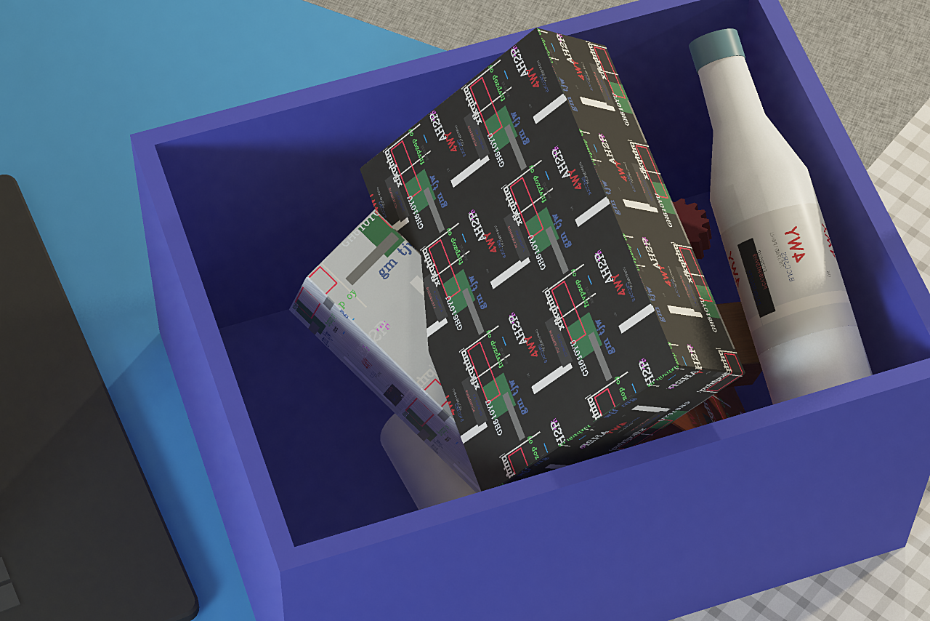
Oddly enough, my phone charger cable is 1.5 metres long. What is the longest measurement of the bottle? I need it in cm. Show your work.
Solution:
Distance from the camera ≈ 154.6 cm
Endpoints: (711, 33), (822, 389)
Apparent size = √((822 − 711)² + (389 − 33)²) = 373 px
Focal length ≈ 2670 px
Real size = distance from the camera × apparent size ÷ focal length = 154.6 × 373 ÷ 2670 = 21.6 cm
